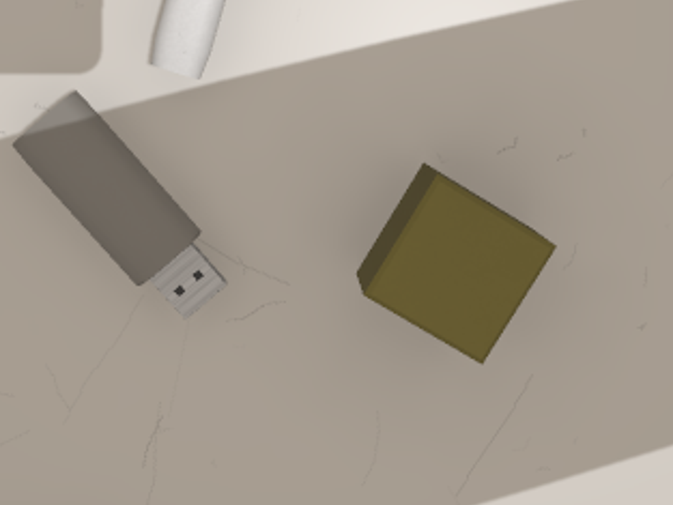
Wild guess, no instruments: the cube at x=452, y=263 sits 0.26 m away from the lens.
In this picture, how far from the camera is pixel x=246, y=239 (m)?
0.289
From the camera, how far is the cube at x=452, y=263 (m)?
0.263
